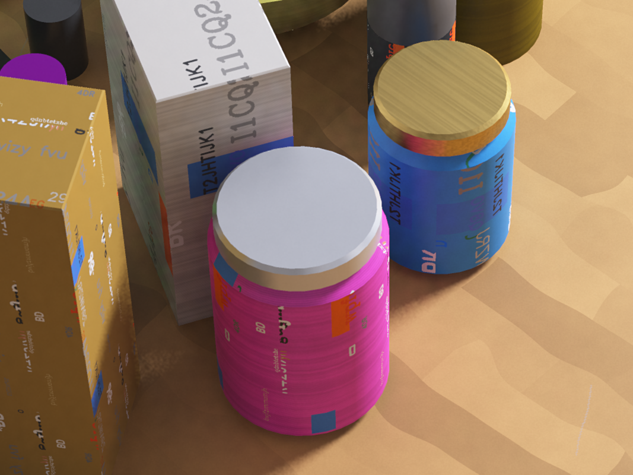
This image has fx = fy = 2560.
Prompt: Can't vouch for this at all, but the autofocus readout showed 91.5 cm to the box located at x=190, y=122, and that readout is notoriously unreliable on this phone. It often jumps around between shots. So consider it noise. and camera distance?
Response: about 112.4 cm

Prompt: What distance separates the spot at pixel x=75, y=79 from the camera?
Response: about 133.4 cm

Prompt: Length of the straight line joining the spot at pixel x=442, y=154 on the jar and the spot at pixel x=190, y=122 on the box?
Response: about 12.5 cm

